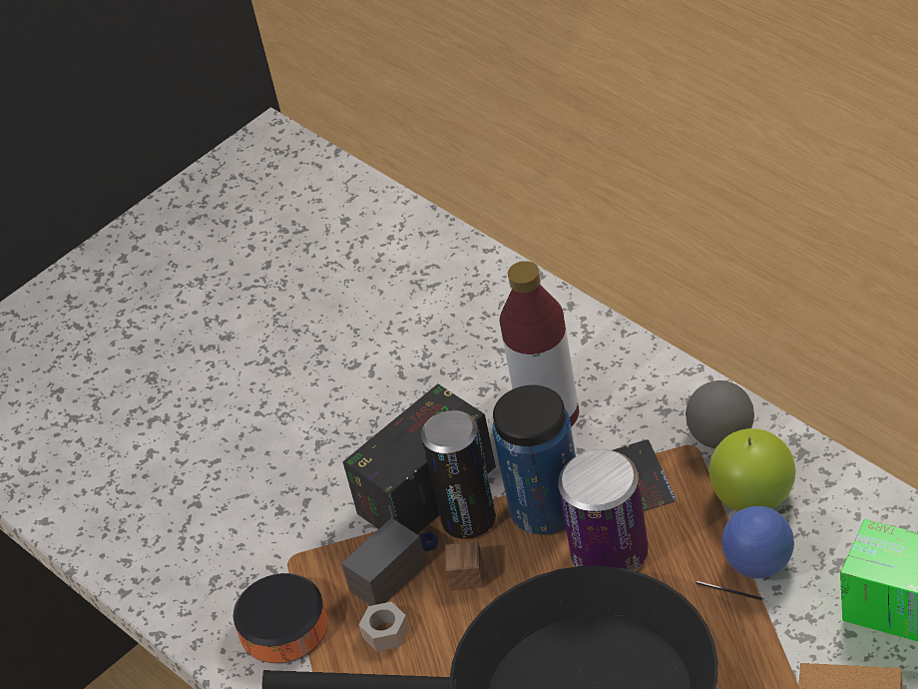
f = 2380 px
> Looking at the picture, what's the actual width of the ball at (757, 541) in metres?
0.07
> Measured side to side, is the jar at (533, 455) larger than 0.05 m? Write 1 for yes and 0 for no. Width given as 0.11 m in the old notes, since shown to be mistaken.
1
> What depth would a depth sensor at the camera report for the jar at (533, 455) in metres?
2.19
